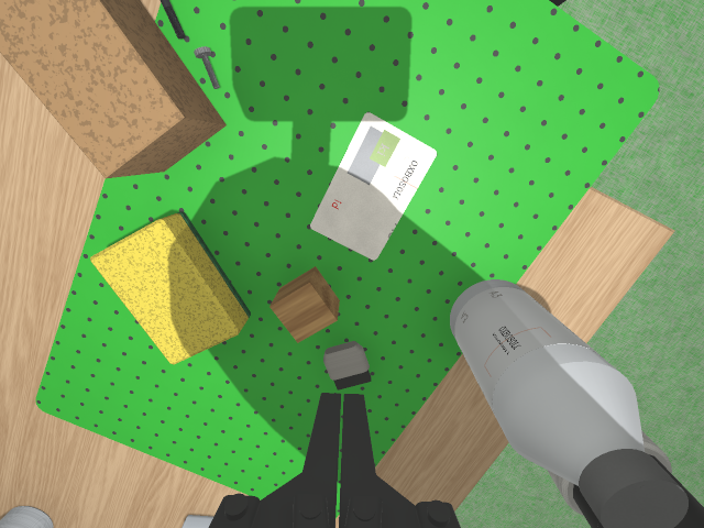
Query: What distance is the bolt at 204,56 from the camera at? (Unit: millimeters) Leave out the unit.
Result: 206
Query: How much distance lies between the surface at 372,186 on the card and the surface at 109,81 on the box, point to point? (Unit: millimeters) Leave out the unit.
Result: 151
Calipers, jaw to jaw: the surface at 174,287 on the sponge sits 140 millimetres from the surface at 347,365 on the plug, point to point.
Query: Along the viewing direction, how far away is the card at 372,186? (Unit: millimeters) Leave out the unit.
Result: 241
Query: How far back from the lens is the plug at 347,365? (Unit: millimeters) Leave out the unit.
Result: 275
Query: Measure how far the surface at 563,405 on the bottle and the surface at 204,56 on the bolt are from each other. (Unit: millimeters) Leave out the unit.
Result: 272
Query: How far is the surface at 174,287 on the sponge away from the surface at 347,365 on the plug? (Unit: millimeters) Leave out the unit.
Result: 140
